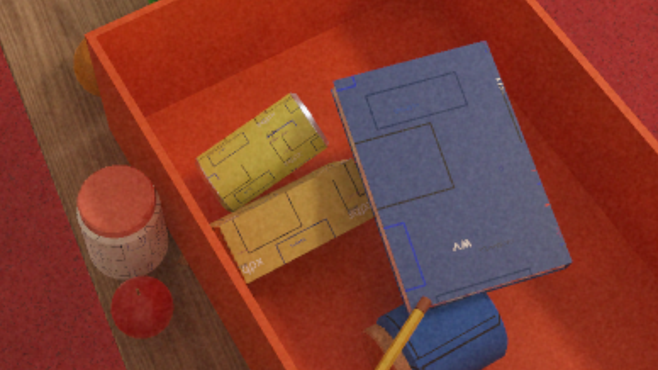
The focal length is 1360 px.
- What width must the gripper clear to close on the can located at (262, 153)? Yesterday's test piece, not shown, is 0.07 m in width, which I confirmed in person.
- 0.06 m
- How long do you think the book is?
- 0.23 m
